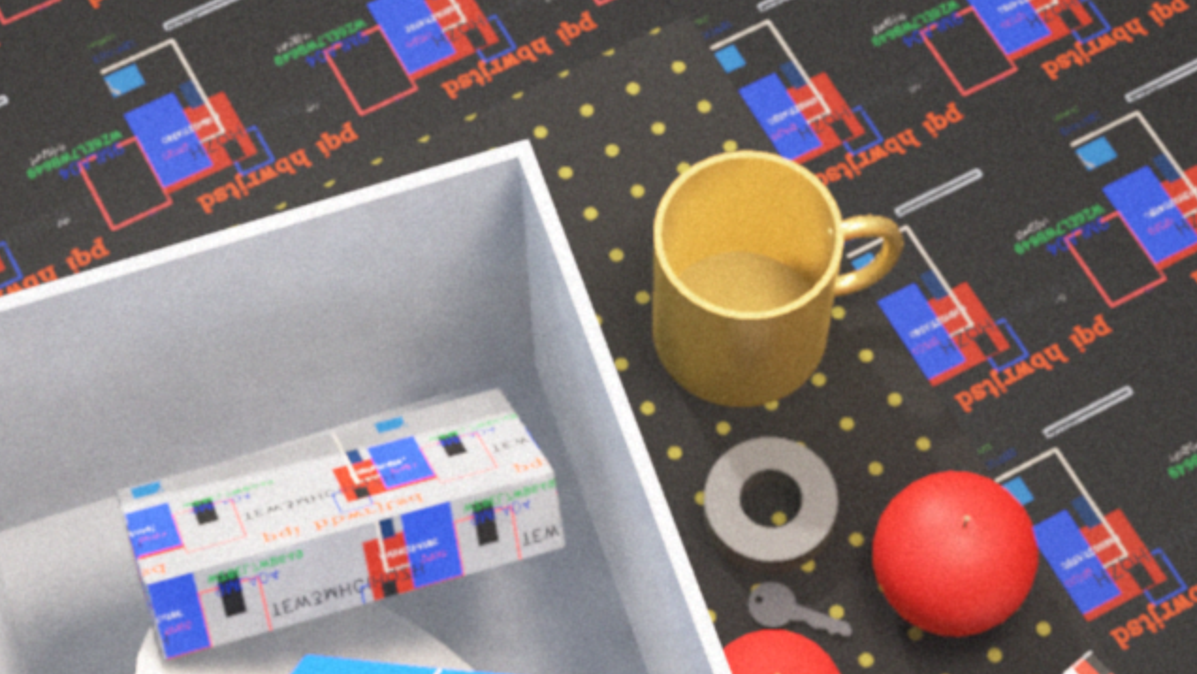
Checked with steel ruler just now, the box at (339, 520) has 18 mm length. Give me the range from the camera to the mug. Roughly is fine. 132 cm
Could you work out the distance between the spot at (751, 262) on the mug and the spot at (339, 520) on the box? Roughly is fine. 34 cm
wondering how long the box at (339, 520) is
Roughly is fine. It looks closer to 18 cm, so I'd double-check that 18 mm.
